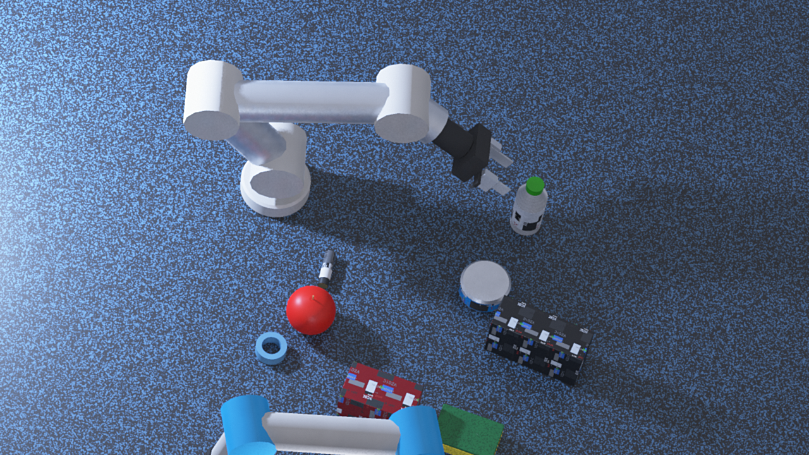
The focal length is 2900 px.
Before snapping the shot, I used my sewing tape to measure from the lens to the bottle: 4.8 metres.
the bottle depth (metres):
4.8
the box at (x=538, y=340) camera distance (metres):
4.7
